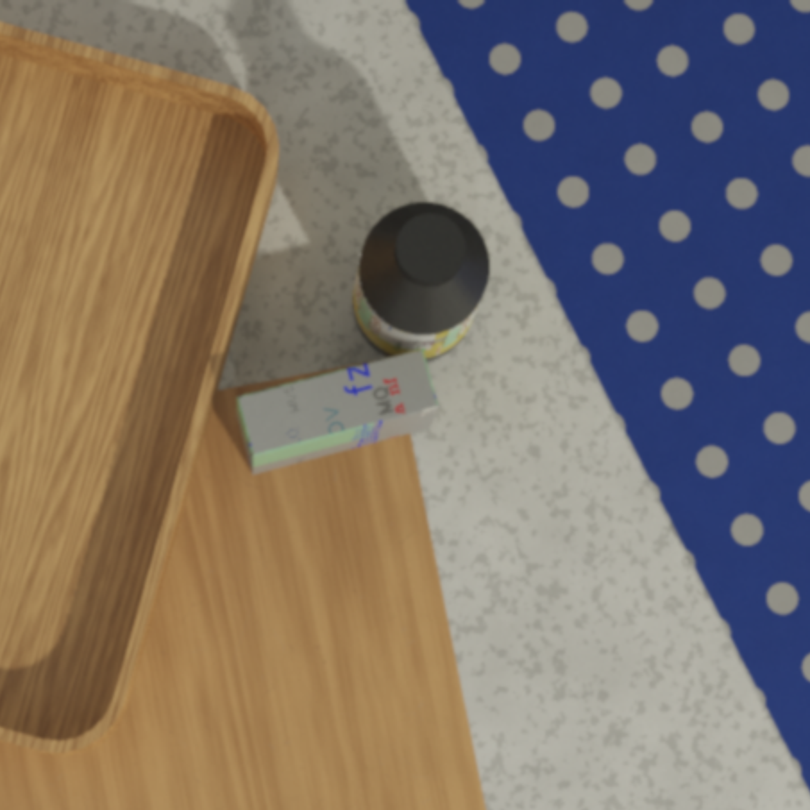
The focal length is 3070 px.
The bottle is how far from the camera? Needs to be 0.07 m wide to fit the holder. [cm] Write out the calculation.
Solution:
Actual span ≈ 5.7 cm
Edge pixels: (357, 269), (483, 294)
Apparent span = √((483 - 357)² + (294 - 269)²) = 128 px
Distance from the camera = focal length · actual span / apparent span = 3070 · 5.7 / 128 = 136.7 cm
